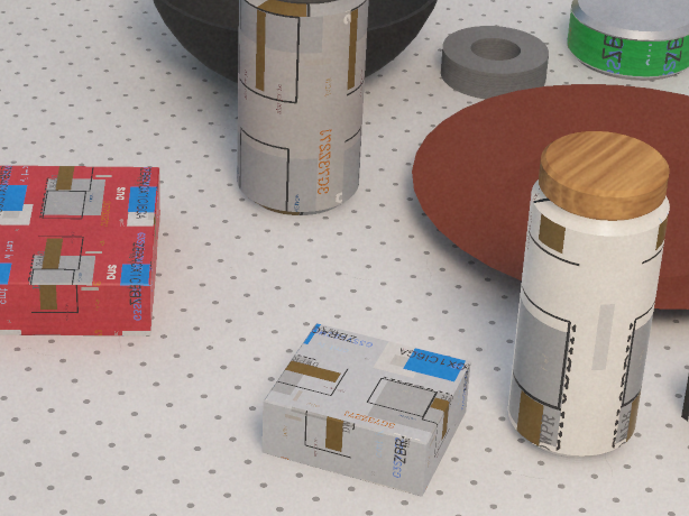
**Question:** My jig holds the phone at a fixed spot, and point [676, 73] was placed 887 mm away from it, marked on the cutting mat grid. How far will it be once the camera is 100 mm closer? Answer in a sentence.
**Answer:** That comes to 787 mm.

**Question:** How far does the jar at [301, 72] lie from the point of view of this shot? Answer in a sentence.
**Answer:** It's 728 mm away.

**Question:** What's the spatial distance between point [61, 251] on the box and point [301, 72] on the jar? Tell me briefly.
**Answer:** 120 mm

